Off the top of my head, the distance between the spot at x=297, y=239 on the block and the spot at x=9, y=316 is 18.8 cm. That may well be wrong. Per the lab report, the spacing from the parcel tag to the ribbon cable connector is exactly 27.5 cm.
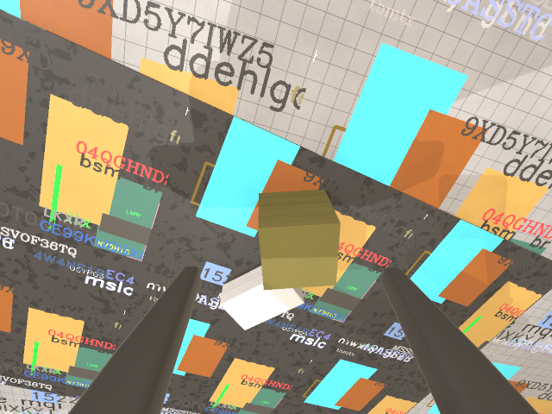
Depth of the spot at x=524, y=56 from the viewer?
~16.3 cm

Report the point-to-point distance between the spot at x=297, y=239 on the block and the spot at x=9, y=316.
~25.6 cm

